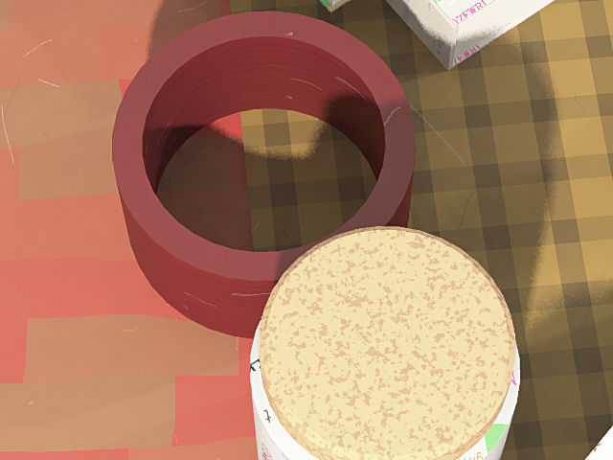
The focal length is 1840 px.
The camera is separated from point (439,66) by 64 cm.
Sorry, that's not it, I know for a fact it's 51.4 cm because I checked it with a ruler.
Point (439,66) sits 51.4 cm from the camera.
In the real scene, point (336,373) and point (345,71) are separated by 11.3 cm, point to point.
